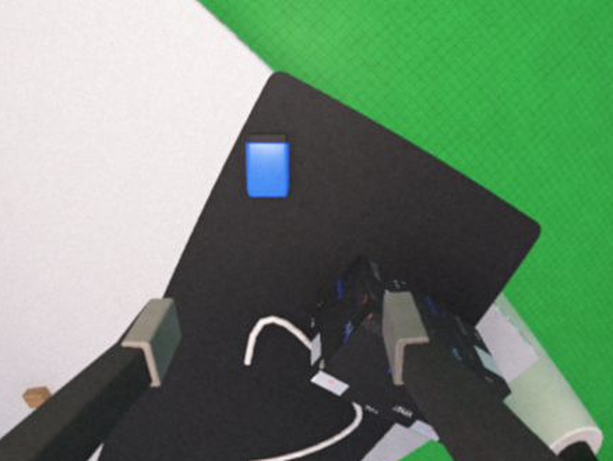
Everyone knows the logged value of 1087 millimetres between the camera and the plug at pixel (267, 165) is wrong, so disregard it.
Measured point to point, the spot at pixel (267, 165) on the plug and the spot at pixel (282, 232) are 59 millimetres apart.
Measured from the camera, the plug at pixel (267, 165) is 339 millimetres away.
